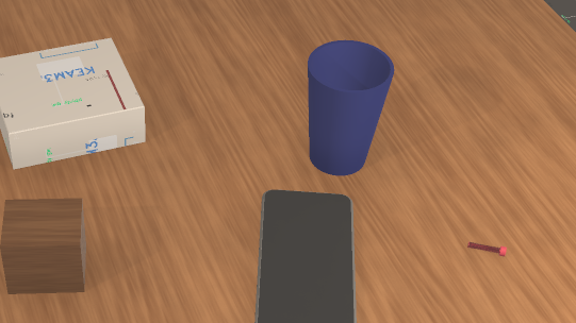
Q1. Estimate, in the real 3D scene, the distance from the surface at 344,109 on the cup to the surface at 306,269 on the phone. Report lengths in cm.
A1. 13

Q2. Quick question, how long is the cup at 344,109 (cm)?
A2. 11

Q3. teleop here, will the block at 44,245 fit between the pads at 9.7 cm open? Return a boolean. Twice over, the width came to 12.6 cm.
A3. false

